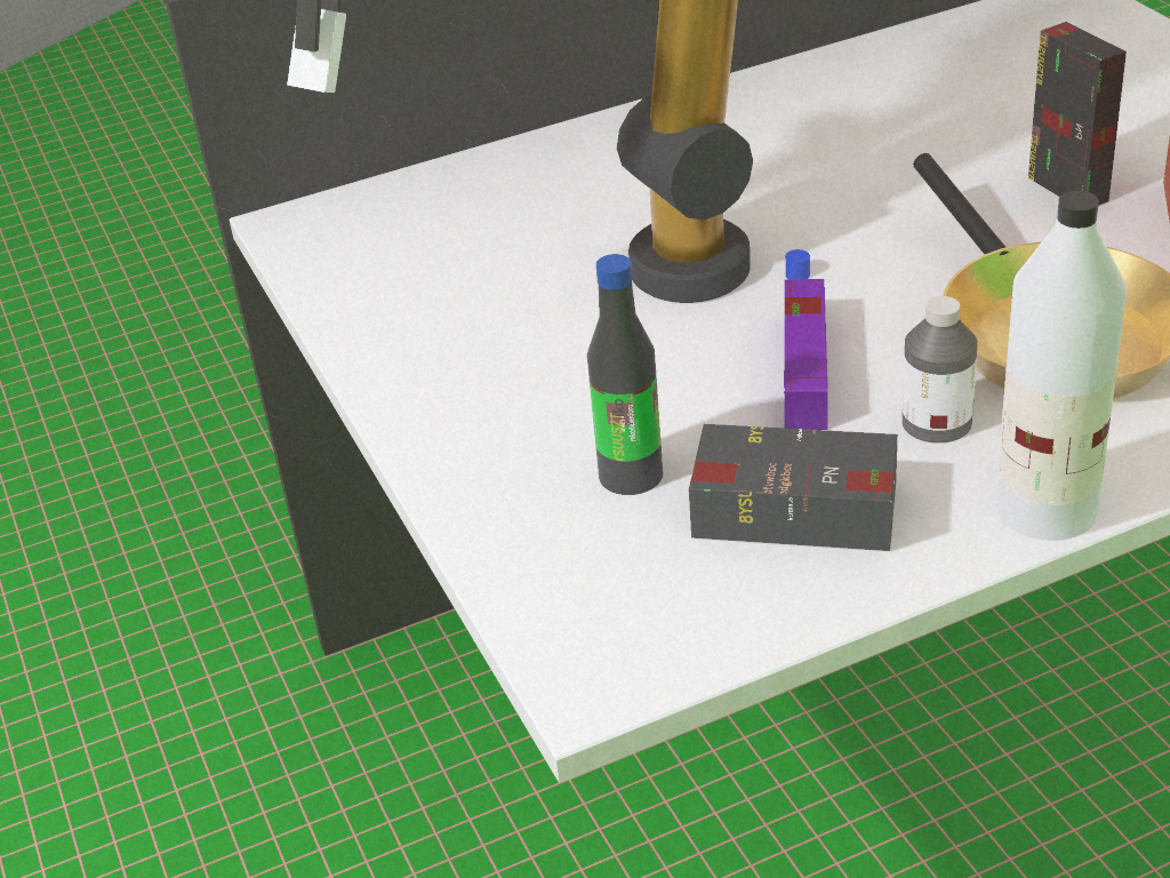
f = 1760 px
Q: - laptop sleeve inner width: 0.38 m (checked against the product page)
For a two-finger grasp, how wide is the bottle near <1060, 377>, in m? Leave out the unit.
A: 0.09
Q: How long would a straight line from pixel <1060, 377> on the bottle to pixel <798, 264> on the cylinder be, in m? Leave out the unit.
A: 0.49
